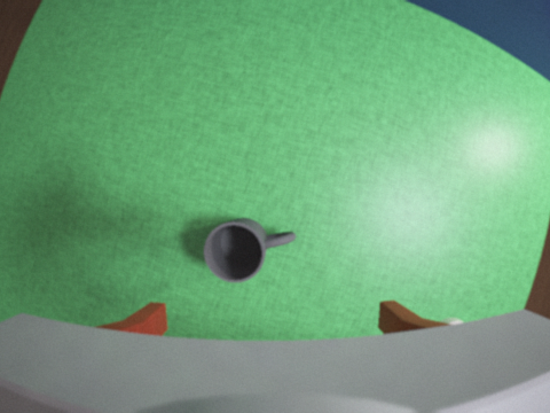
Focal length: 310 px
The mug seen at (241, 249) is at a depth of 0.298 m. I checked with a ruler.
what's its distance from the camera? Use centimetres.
29.8 centimetres from the camera.
